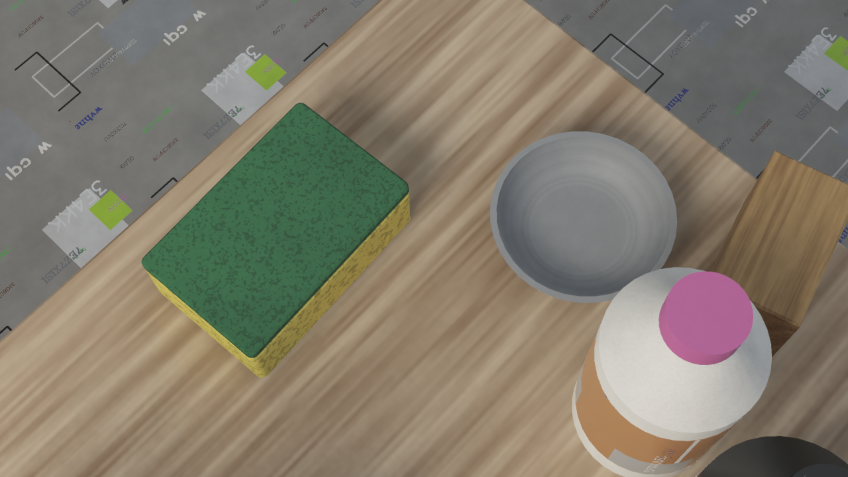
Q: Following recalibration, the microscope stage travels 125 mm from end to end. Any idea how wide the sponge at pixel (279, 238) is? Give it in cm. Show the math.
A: Depth ≈ 53.6 cm
Endpoints: (220, 179), (343, 292)
Apparent span = √((343 - 220)² + (292 - 179)²) = 167 px
Focal length ≈ 1170 px
True span = depth · apparent span / focal length = 53.6 · 167 / 1170 = 7.7 cm
